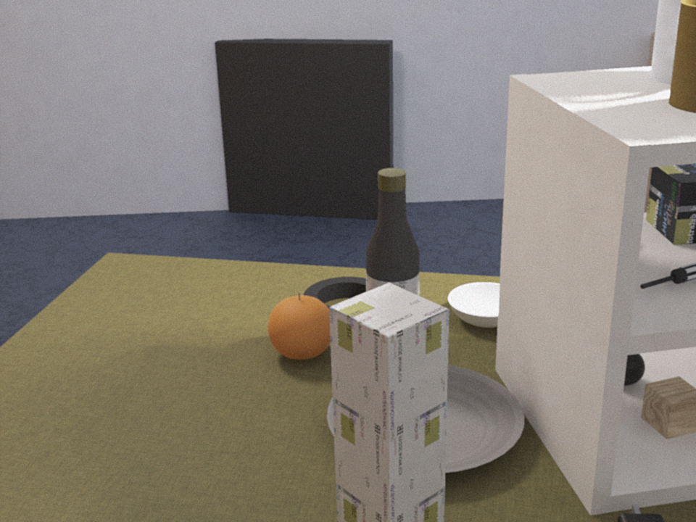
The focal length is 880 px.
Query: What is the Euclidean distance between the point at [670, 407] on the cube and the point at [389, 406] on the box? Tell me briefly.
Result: ~32.1 centimetres
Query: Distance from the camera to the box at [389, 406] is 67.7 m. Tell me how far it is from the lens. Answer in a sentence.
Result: Roughly 67.7 centimetres. The 67.7 m figure must have the wrong number or unit.
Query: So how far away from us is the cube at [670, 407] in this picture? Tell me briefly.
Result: 84.1 centimetres, roughly.
